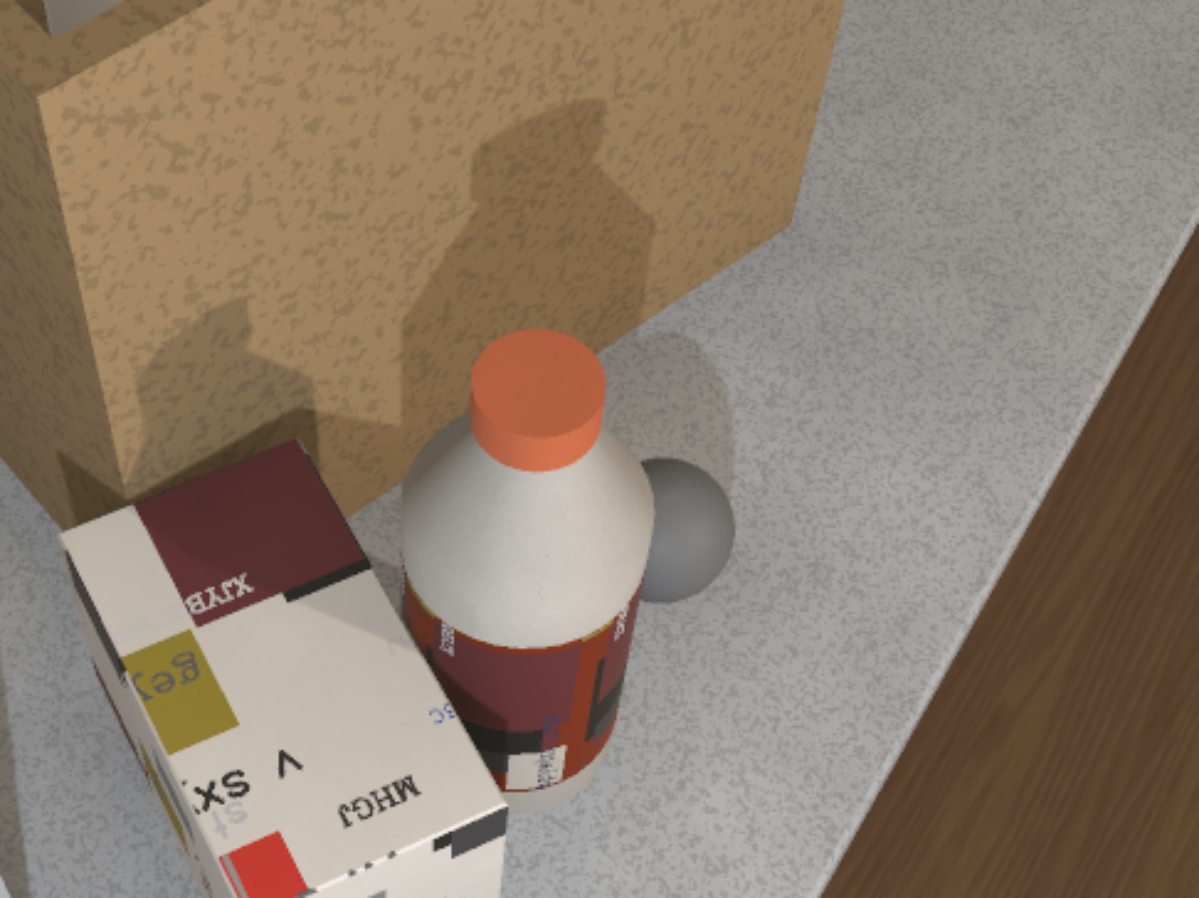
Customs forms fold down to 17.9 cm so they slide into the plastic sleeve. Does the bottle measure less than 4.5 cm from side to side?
No

